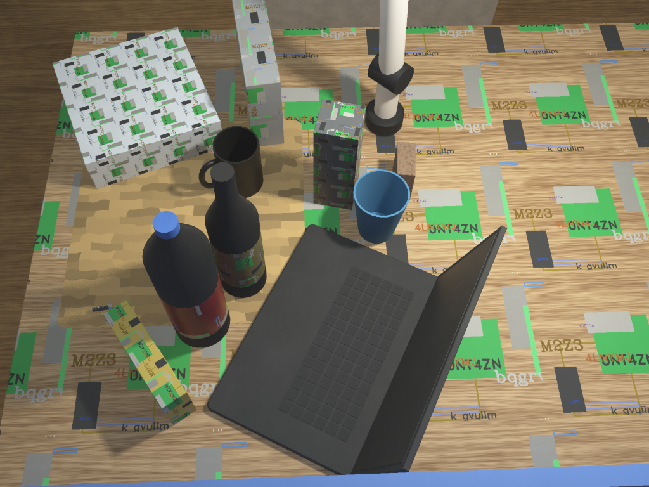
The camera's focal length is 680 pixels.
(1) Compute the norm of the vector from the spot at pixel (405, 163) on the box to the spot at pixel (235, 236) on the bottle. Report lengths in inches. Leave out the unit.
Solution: 13.9
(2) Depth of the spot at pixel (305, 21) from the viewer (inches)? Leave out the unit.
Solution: 97.5
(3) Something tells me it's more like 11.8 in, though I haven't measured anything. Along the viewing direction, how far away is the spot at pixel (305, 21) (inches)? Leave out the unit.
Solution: 97.5
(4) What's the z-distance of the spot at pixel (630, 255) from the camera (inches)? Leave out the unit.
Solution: 45.1
